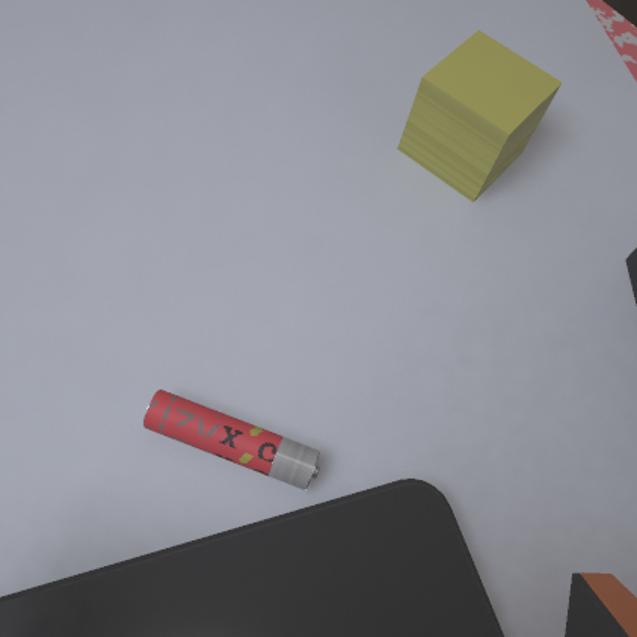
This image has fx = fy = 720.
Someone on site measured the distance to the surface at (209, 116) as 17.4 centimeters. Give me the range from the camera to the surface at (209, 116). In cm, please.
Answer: 17.4 centimeters
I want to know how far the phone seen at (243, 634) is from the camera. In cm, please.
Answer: 11.4 centimeters
